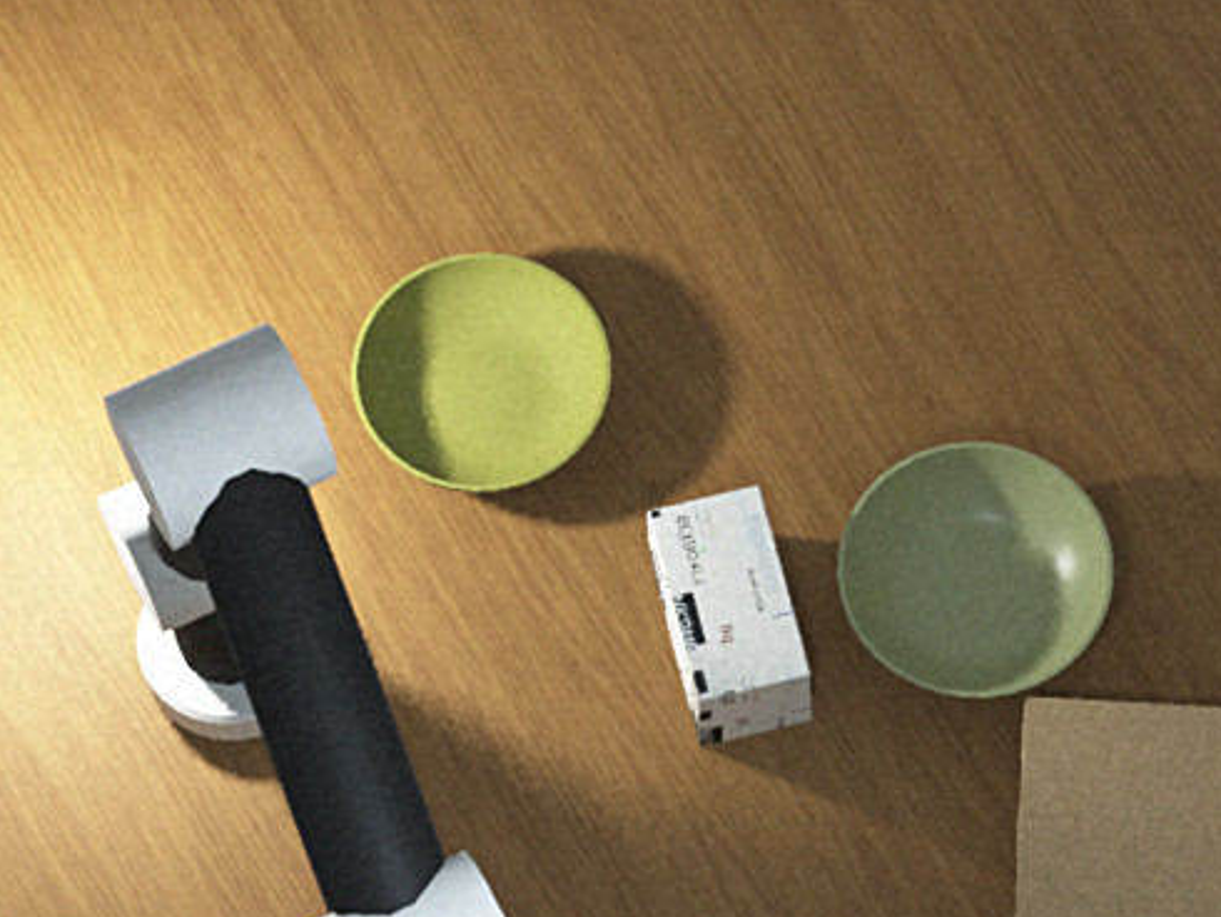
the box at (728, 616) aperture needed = 0.07 m
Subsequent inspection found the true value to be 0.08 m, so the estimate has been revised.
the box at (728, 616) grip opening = 0.08 m
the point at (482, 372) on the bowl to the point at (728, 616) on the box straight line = 0.29 m
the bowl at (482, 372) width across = 0.18 m
